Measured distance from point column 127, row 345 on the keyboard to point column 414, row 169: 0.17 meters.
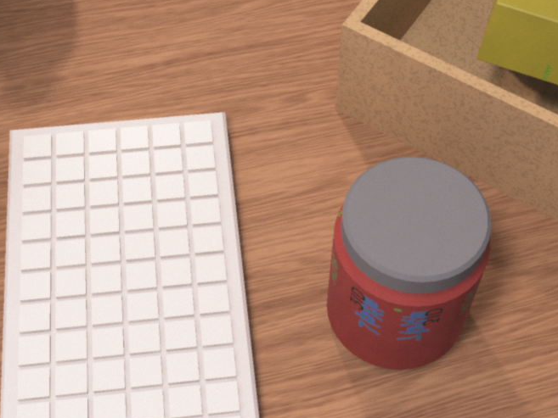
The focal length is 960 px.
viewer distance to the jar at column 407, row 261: 0.42 meters
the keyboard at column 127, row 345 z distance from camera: 0.49 meters
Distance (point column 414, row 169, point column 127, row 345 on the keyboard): 0.17 meters
